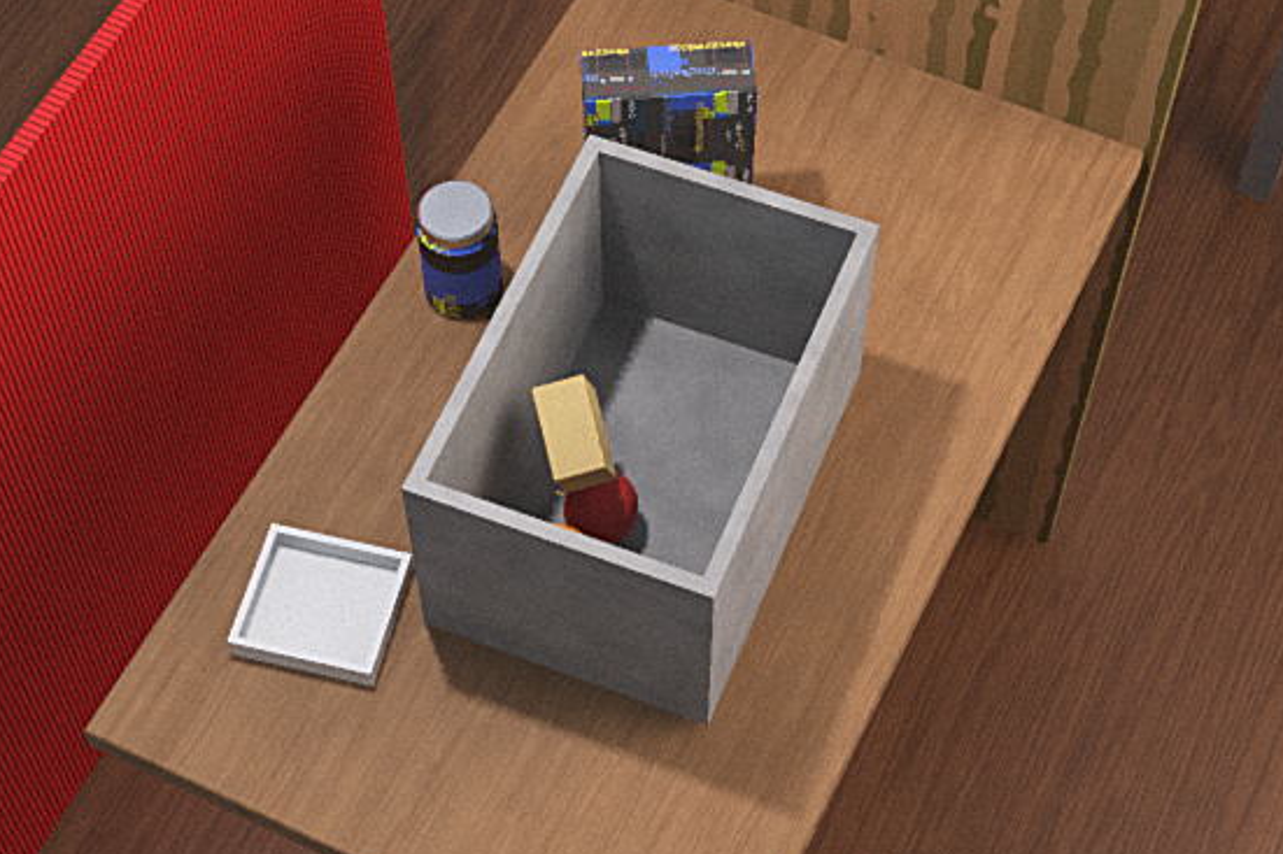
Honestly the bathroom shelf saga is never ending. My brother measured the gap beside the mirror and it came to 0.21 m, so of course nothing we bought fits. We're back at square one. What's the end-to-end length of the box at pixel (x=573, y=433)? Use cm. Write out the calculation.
Distance from the camera ≈ 204.1 cm
Edges: (561, 382), (587, 486)
Apparent span = √((587 - 561)² + (486 - 382)²) = 107 px
Focal length ≈ 2460 px
Actual span = distance from the camera · apparent span / focal length = 204.1 · 107 / 2460 = 8.9 cm
